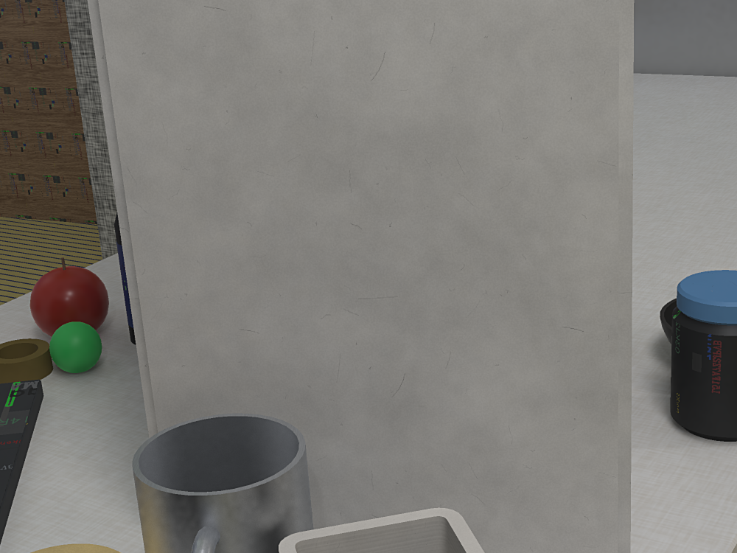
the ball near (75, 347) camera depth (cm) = 92.7
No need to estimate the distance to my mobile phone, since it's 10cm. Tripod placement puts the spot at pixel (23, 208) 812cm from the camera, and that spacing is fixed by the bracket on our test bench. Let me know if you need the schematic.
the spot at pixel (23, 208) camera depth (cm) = 812
